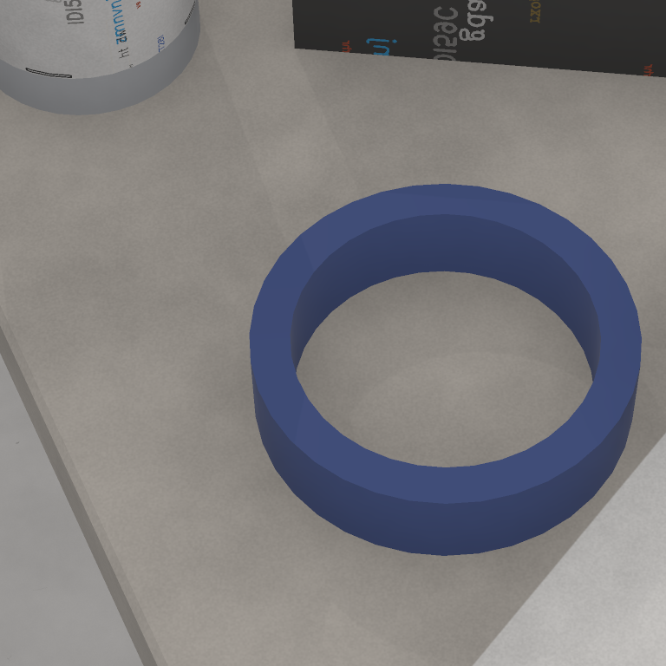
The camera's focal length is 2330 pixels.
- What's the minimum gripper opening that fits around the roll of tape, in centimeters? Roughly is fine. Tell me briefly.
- Looks like 9 centimetres.
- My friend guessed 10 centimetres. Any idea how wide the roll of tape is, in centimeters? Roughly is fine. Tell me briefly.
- About 9 centimetres.
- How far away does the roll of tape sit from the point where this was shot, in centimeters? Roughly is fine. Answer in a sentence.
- Its depth is about 60 centimetres.
